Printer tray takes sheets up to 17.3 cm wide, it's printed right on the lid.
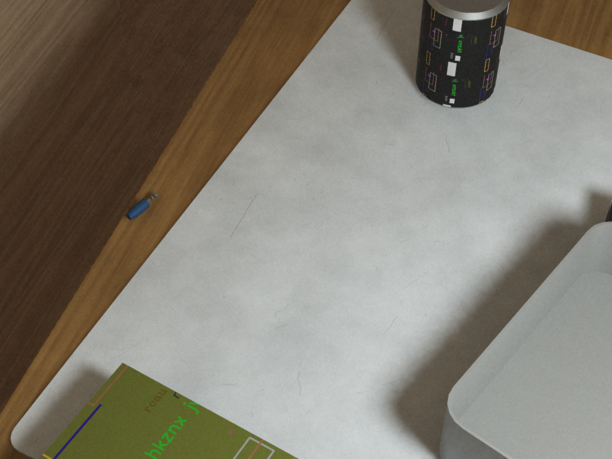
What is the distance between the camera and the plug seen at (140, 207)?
97.3 cm

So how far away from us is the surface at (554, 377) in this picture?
86.8 cm

